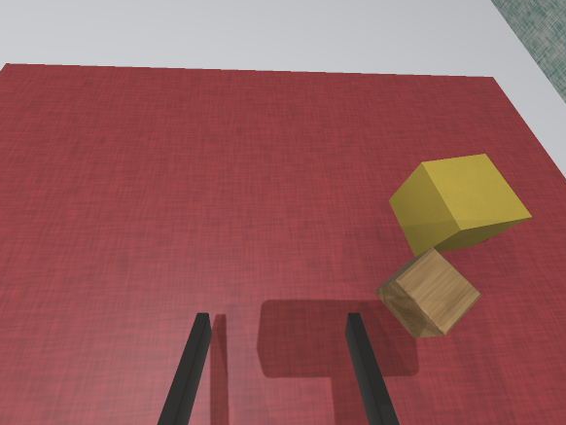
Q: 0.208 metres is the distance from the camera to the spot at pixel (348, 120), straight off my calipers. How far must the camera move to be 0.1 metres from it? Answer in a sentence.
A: That would be 0.108 metres.
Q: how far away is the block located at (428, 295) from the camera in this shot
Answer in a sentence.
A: Relative to the camera, the block located at (428, 295) sits at a depth of 0.118 metres.
